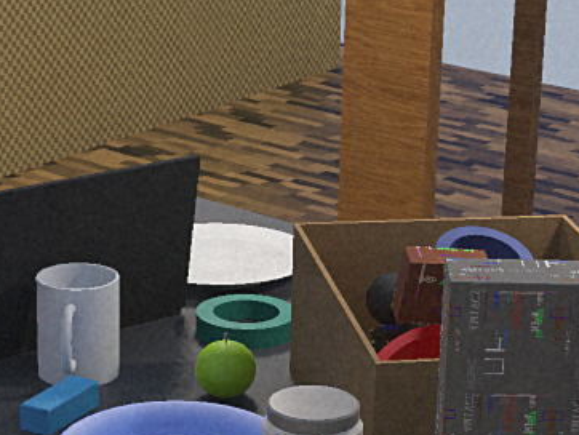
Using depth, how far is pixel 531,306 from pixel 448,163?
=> Approx. 4.68 metres
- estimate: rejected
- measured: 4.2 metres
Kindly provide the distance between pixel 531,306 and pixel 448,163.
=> 4.2 metres
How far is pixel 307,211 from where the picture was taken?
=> Approx. 5.04 metres
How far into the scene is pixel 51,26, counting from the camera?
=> Approx. 5.34 metres
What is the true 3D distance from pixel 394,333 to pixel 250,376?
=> Approx. 0.14 metres
